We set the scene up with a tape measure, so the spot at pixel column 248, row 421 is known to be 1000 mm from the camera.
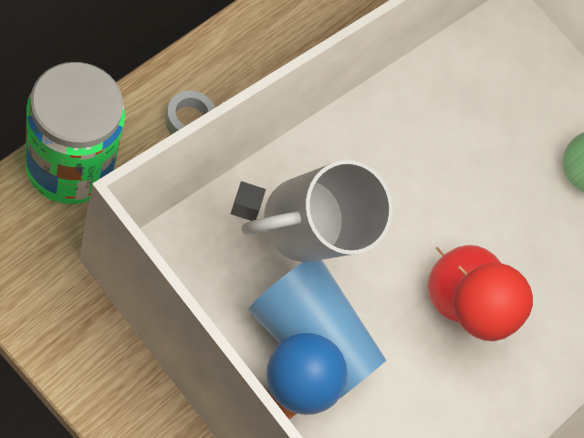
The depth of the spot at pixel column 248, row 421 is 1000 mm.
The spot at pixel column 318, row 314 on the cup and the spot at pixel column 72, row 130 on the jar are 326 mm apart.
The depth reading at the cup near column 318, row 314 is 1108 mm.
